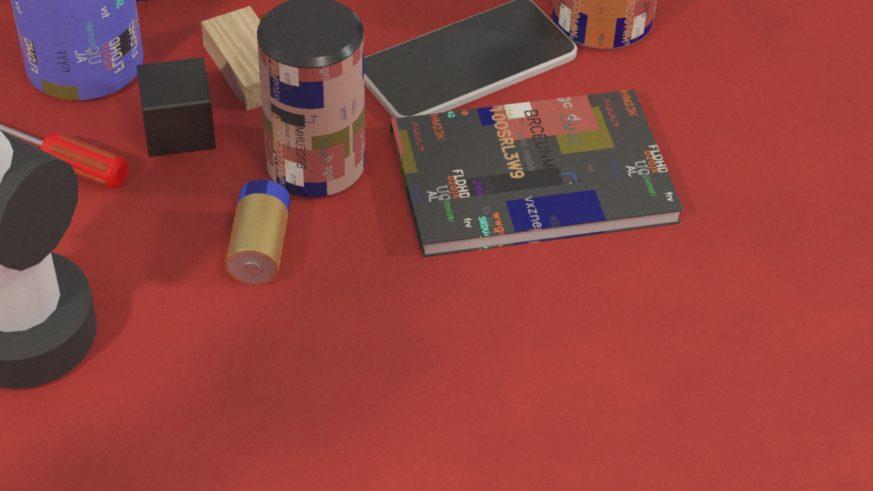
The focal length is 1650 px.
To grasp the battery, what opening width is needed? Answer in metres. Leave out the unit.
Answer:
0.032
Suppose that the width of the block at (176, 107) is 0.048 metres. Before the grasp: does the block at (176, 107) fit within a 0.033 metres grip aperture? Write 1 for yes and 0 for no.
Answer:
0
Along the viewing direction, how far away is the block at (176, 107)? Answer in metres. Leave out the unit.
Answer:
1.142
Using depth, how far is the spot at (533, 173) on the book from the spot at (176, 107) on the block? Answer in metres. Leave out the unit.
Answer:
0.252
